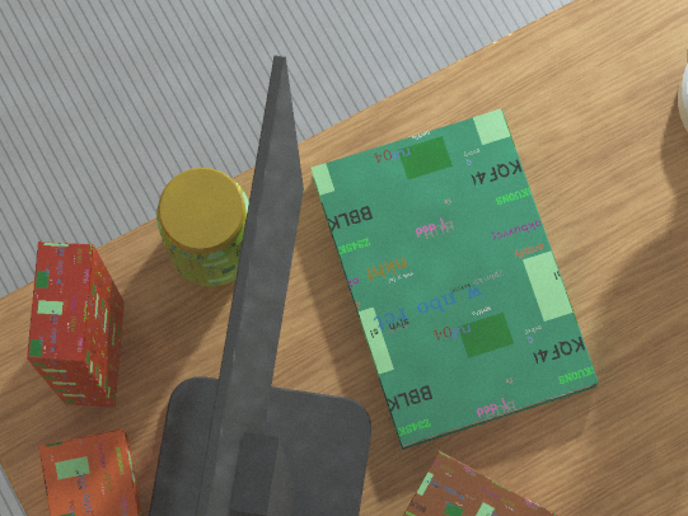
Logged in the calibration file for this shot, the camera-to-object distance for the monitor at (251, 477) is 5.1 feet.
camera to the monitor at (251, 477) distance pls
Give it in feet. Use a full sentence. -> The camera sees the monitor at (251, 477) at a depth of 5.1 feet.
